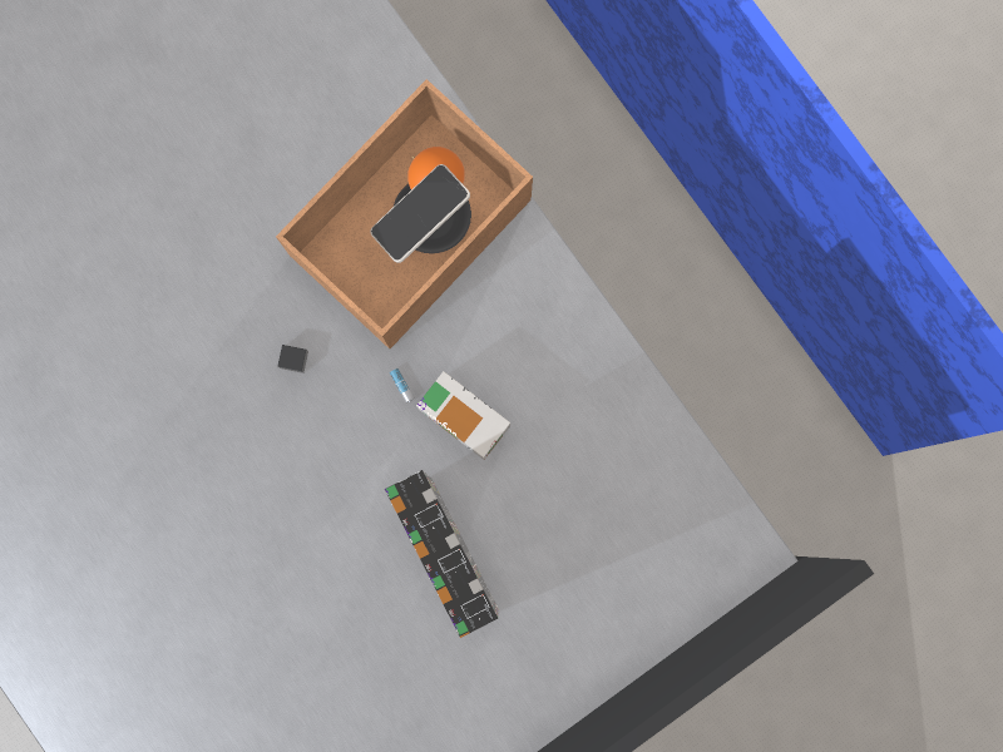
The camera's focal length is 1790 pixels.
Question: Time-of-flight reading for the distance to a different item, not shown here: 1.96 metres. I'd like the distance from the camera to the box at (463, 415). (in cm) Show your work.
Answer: Real size ≈ 6.1 cm
Opposite edges: (450, 432), (477, 397)
Apparent size = sqrt((477 - 450)^2 + (432 - 397)^2) = 44 px
Depth = focal length * real size / apparent size = 1790 * 6.1 / 44 = 248.2 cm
